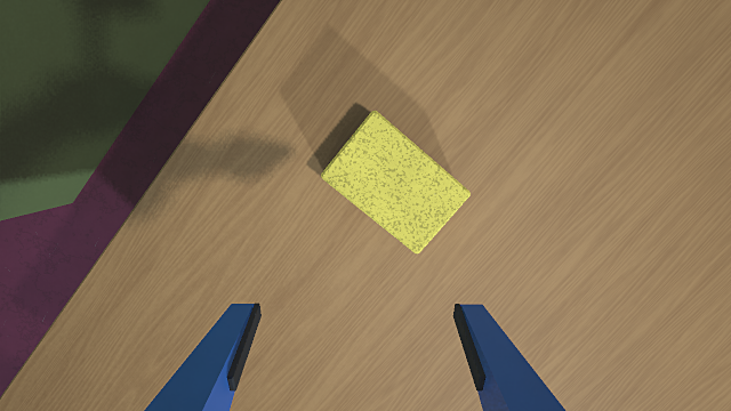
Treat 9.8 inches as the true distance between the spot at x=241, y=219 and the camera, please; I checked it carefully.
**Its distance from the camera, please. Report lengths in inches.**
The depth is 9.8 inches.

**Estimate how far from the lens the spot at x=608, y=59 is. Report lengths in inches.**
That's 9.4 inches.

